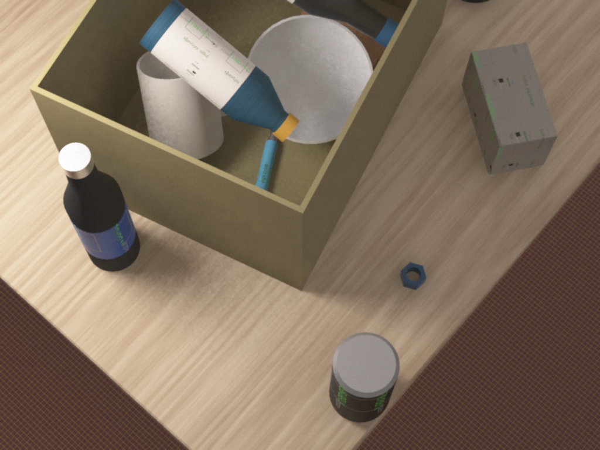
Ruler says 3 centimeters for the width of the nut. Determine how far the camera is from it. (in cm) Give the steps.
True size = 3.0 cm (from the question)
Edges: (400, 272), (425, 279)
Size in the image = √((425 - 400)² + (279 - 272)²) = 26 px
Focal length ≈ 1040 px
Distance from the camera = focal length × true size / size in the image = 1040 × 3.0 / 26 = 120.0 cm
